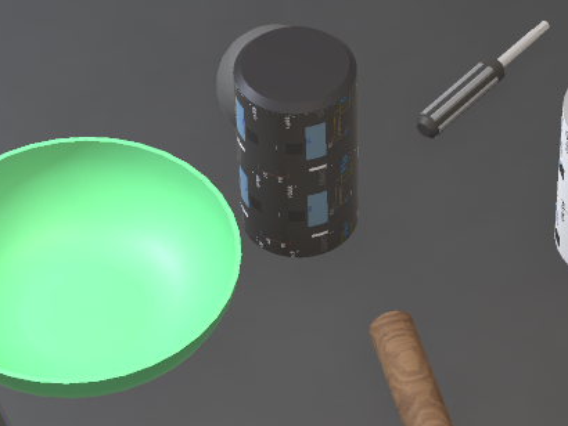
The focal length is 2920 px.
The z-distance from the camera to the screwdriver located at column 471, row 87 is 1.7 m.
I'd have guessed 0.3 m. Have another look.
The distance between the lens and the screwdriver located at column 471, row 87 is 1.7 m.
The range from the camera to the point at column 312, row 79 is 1.5 m.
